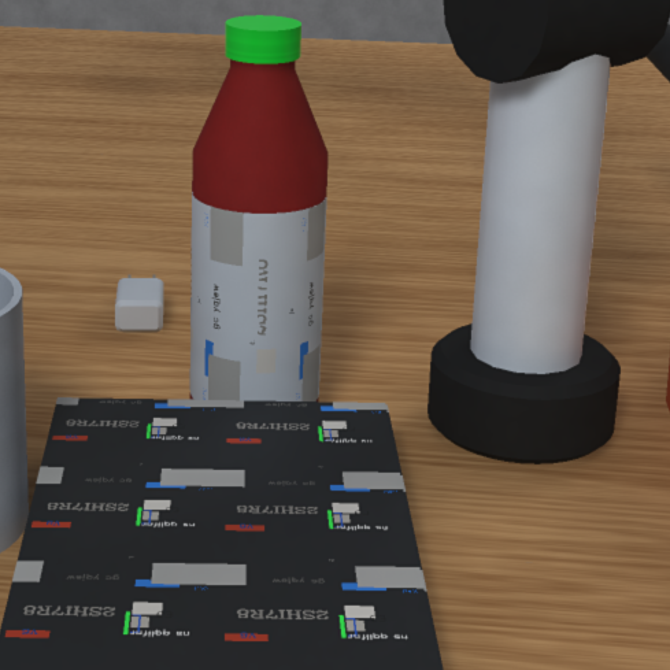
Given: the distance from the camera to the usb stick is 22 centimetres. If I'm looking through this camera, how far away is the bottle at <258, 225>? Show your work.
True size ≈ 5.4 cm
Endpoints: (193, 207), (326, 209)
Size in pixels = √((326 - 193)² + (209 - 207)²) = 133 px
Focal length ≈ 1590 px
Depth = focal length × true size / size in pixels = 1590 × 5.4 / 133 = 64.6 cm
